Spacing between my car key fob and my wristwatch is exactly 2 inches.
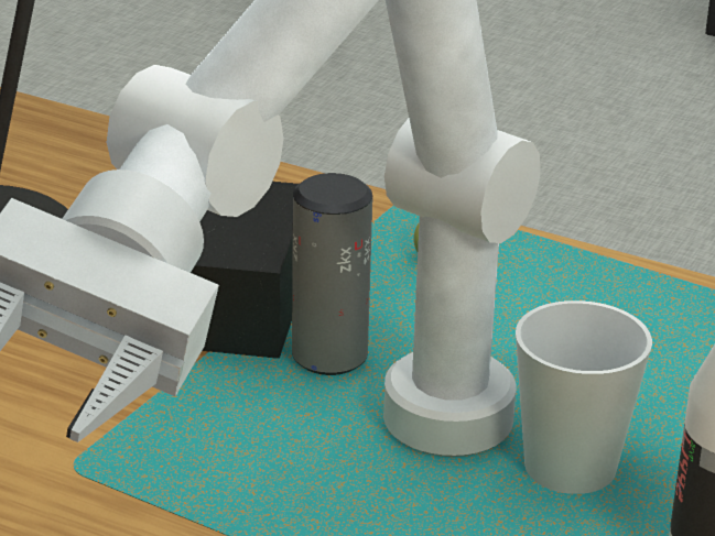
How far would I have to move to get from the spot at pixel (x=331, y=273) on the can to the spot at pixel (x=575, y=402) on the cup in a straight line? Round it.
8 inches
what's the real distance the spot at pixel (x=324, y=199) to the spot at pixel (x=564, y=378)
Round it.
8 inches
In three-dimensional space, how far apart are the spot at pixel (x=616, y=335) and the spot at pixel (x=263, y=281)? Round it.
10 inches
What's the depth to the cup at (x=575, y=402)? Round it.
47 inches
